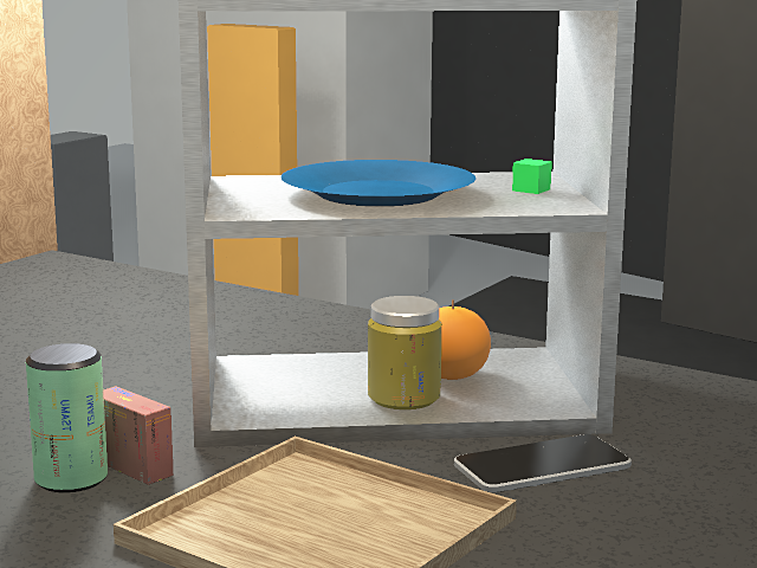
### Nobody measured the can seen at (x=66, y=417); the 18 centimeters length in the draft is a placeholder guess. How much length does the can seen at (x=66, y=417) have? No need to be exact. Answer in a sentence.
I'd say 13 centimeters.

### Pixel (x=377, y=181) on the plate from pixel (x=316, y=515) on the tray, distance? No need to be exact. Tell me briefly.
Straight line: 41 centimeters.

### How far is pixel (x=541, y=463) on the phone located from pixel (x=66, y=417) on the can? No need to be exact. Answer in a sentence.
It comes to 44 centimeters.

